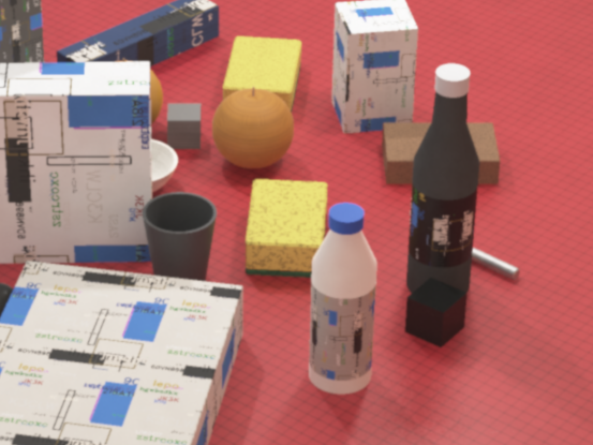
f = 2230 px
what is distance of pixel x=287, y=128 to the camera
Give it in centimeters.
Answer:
225 cm.
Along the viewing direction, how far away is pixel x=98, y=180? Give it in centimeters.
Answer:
208 cm.
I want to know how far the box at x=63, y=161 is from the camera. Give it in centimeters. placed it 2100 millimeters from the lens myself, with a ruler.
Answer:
210 cm.
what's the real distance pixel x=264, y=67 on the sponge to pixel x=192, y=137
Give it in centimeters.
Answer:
14 cm.
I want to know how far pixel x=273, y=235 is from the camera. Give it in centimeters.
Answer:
215 cm.
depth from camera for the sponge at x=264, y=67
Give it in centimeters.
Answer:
242 cm.
